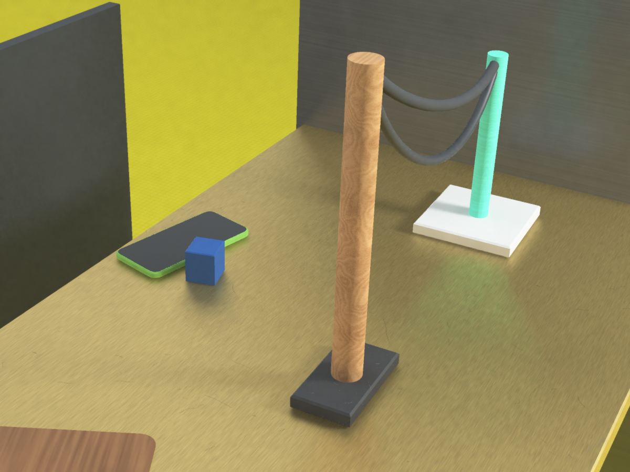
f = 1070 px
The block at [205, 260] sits 113 cm from the camera.
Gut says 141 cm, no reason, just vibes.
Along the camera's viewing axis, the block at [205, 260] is 113 cm out.
